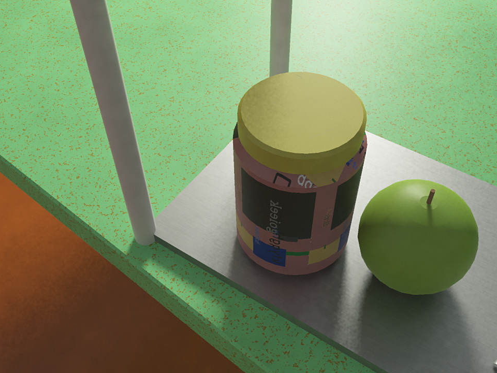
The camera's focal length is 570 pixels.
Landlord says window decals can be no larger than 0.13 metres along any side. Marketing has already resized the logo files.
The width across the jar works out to 0.069 metres.
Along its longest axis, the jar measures 0.121 metres.
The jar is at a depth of 0.282 metres.
